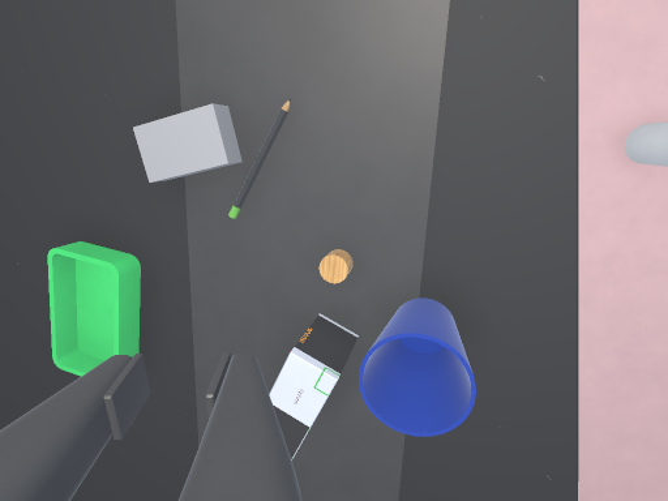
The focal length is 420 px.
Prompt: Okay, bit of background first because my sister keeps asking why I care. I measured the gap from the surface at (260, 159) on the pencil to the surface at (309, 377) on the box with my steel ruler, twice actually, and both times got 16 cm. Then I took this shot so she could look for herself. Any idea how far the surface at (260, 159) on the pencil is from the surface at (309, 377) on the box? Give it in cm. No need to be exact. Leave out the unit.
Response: 16

